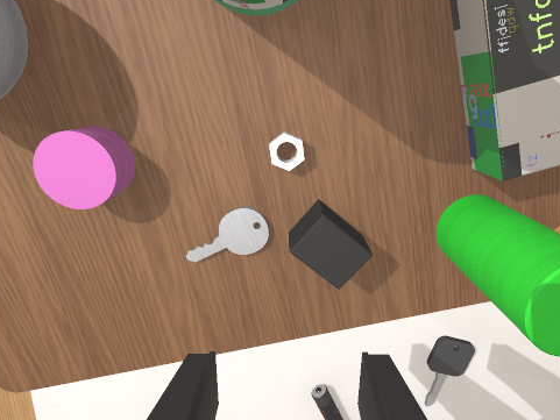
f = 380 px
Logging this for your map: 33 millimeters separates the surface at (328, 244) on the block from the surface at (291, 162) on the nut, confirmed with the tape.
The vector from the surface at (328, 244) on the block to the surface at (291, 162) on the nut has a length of 33 millimeters.
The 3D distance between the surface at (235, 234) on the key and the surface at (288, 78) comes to 62 millimeters.
